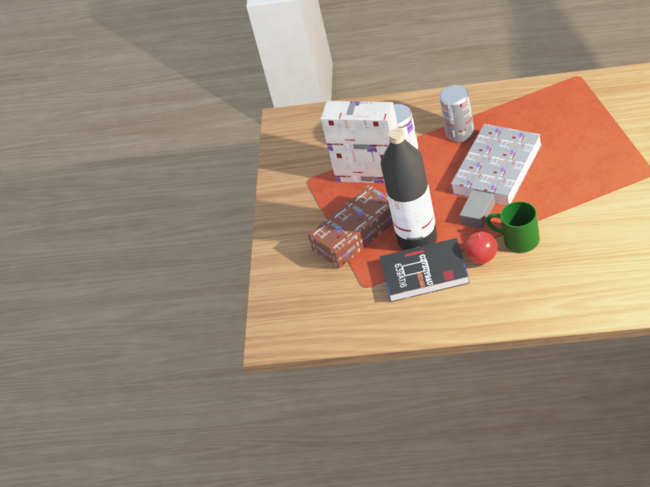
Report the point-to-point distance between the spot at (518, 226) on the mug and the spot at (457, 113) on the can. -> Approx. 0.37 meters
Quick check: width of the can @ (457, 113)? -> Approx. 0.06 meters
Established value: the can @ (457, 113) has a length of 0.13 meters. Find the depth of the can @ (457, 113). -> Approx. 3.59 meters
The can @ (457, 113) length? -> 0.13 meters
